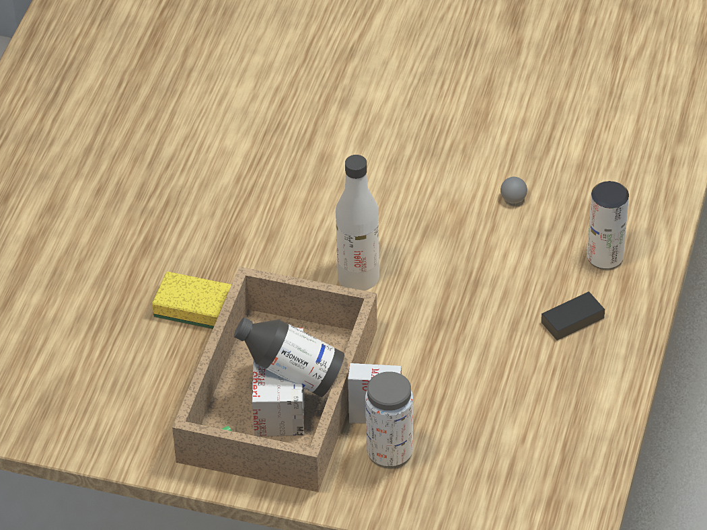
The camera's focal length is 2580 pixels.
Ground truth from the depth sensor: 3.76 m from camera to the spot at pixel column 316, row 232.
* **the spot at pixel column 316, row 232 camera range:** 3.76 m.
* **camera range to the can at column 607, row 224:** 3.63 m.
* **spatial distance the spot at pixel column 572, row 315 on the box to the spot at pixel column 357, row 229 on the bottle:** 0.33 m.
